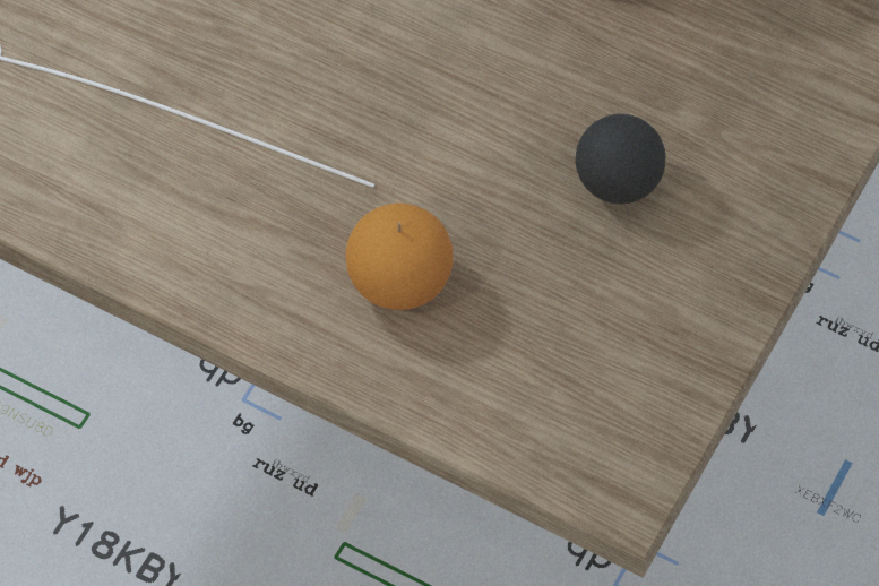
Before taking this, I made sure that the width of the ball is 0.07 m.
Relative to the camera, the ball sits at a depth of 2.64 m.
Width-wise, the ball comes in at 0.07 m.
